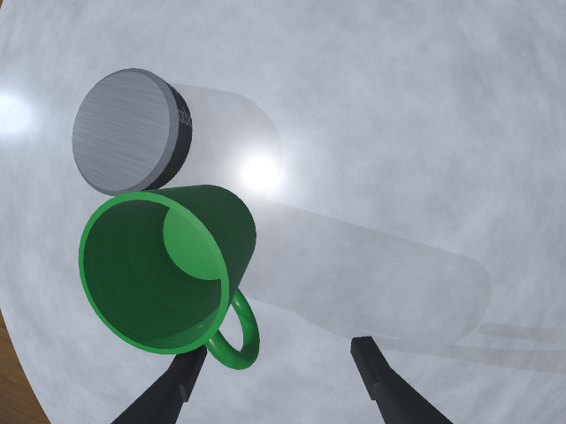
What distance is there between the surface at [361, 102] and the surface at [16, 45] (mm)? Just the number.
356

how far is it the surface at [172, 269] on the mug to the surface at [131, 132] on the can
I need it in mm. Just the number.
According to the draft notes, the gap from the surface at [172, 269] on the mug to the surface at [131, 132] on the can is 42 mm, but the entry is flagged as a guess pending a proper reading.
95

